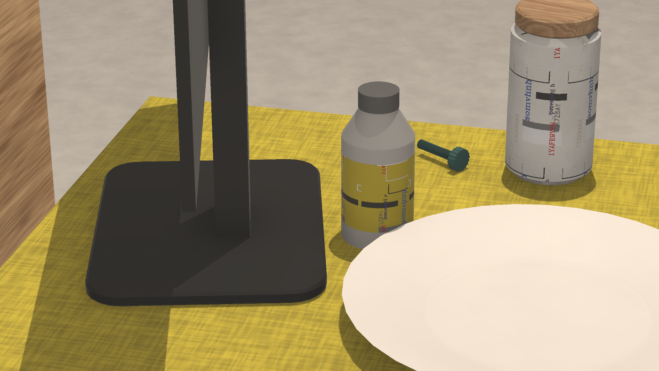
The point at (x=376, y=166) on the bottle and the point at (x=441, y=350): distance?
~16.9 cm
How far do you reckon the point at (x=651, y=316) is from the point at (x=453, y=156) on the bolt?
~26.6 cm
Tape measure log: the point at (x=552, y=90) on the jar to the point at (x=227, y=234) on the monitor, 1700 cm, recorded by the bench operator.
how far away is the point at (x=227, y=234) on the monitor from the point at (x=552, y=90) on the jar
1700 cm can't be right. It looks like about 27.6 cm.
